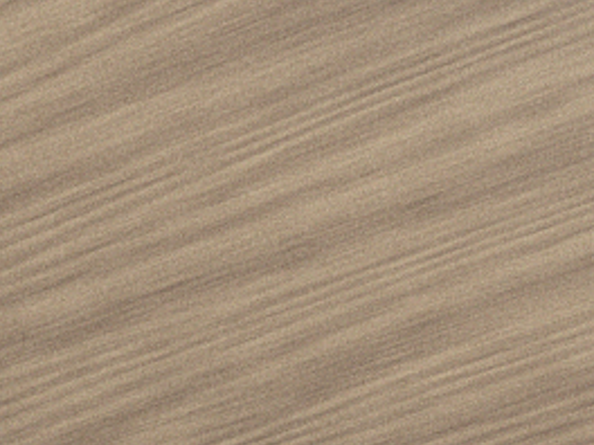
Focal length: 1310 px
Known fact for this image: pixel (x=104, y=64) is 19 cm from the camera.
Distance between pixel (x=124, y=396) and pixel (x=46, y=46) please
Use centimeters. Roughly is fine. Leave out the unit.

6

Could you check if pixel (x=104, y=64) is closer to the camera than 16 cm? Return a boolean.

False

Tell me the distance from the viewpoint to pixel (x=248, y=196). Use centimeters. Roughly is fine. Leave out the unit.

20

